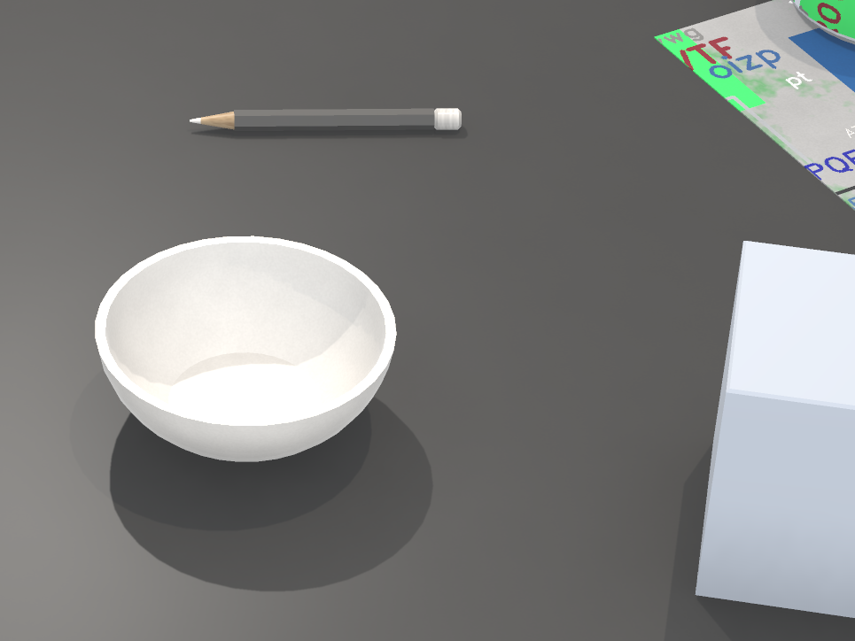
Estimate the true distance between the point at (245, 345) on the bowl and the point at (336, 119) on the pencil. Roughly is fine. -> around 12 cm
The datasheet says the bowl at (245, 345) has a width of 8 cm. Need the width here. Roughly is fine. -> 8 cm
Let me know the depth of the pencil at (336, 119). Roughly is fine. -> around 92 cm
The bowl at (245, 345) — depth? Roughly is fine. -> around 83 cm
